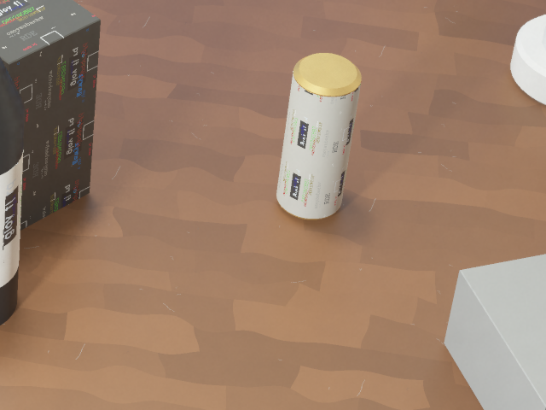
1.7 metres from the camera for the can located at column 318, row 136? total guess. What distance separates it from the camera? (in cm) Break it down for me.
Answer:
Actual size: about 5.2 cm
Edge pixels: (285, 131), (351, 141)
Apparent size = sqrt((351 - 285)^2 + (141 - 131)^2) = 67 px
Focal length: about 2250 px
Depth = focal length * actual size / apparent size = 2250 * 5.2 / 67 = 174.6 cm
